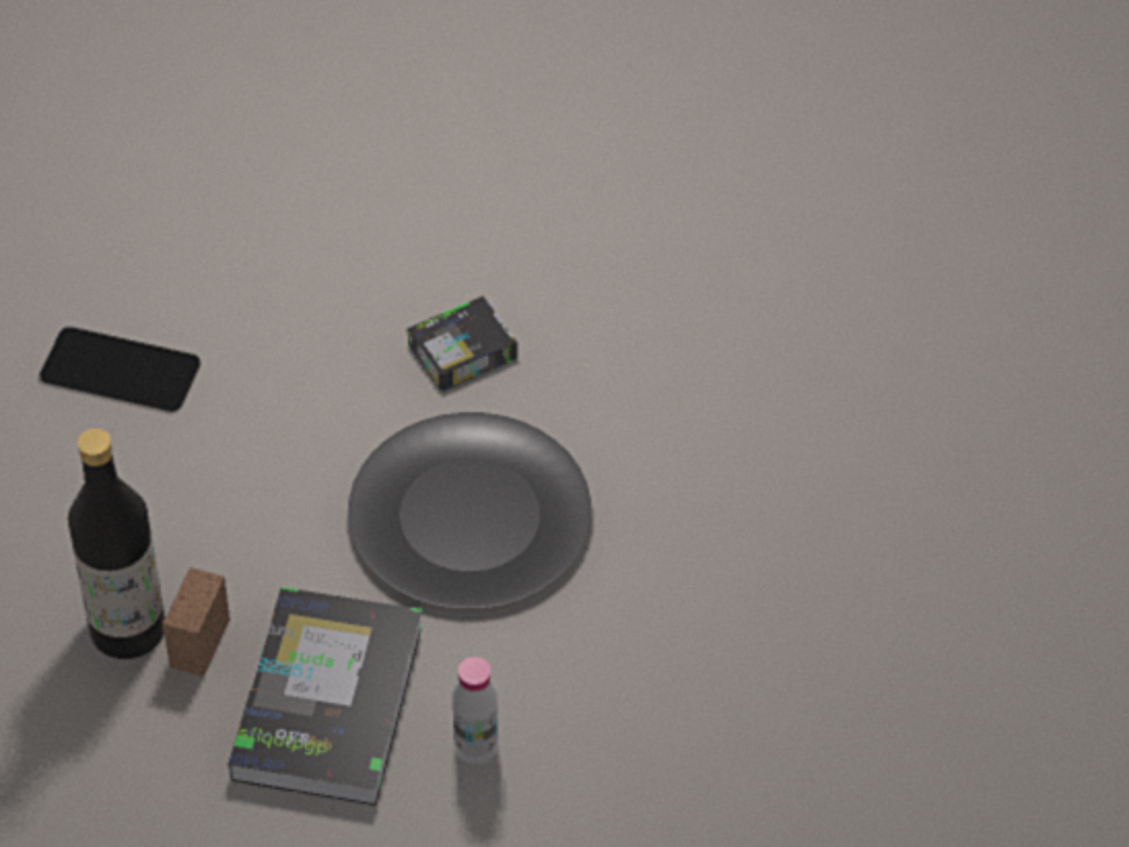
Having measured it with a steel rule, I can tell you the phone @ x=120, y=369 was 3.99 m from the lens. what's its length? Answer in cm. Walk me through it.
Depth = 399.0 cm, as given
Endpoints: (50, 352), (191, 384)
Size in pixels = sqrt((191 - 50)**2 + (384 - 352)**2) = 145 px
Focal length ~ 2930 px
Actual size = depth * size in pixels / focal length = 399.0 * 145 / 2930 = 19.7 cm
